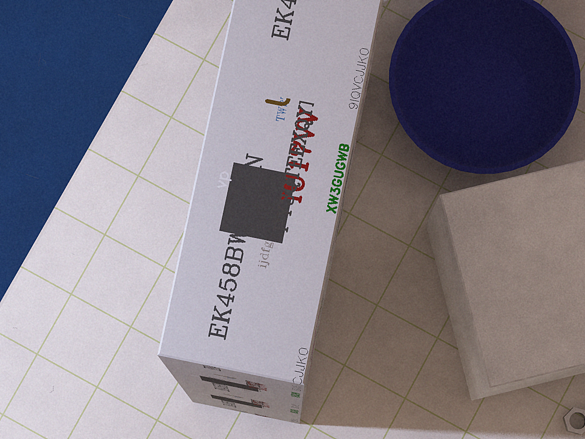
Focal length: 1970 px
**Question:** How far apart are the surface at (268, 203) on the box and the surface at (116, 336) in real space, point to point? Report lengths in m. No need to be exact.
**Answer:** 0.31

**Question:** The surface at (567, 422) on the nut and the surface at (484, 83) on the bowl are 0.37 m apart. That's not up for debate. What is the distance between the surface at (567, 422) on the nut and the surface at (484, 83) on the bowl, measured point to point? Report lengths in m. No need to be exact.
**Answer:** 0.37

